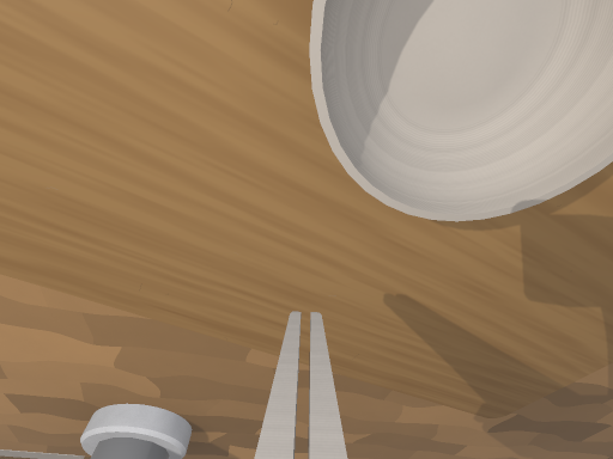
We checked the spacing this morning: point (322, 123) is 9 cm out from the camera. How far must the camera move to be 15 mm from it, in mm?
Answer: It works out to 75 mm.
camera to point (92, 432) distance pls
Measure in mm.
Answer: 246 mm from the camera.
